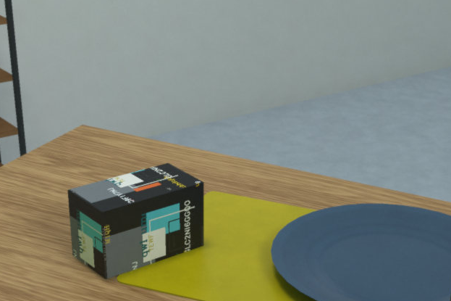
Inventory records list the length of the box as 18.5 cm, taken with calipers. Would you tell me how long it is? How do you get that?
Physical size ≈ 18.5 cm (from the question)
So the length is 18.5 cm.
